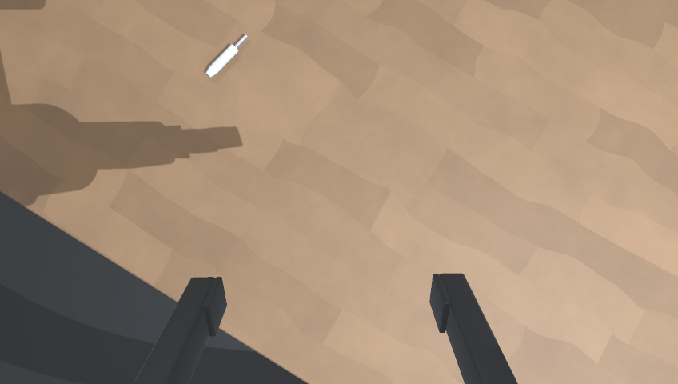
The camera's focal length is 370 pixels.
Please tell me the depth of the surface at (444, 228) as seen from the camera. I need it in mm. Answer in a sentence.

It's about 378 millimetres away.

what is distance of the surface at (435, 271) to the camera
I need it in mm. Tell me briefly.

375 millimetres, roughly.

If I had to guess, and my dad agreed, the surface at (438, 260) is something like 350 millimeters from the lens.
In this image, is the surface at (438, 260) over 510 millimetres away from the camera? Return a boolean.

False

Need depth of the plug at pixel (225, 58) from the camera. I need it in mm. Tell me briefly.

Roughly 380 millimetres from the viewpoint.

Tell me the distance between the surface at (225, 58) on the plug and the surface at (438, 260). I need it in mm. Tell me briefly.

~304 millimetres

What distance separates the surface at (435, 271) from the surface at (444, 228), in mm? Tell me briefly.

About 45 millimetres apart.

